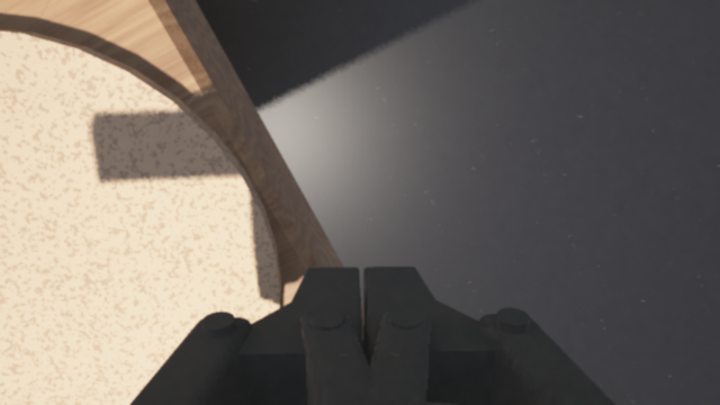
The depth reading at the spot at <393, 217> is 106.2 cm.
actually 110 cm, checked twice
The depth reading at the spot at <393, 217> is 110 cm.
